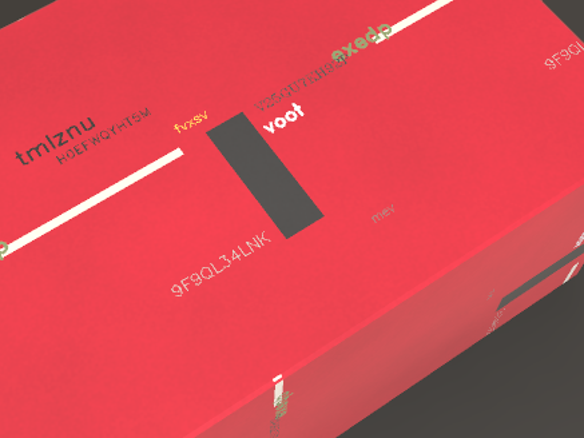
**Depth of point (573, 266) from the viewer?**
26.4 cm

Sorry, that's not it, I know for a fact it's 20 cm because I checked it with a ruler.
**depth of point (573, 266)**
20 cm

